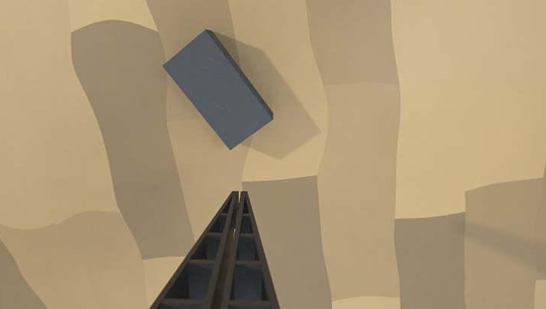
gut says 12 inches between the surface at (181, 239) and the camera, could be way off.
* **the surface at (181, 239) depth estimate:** 11.5 inches
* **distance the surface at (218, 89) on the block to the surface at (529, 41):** 8.9 inches
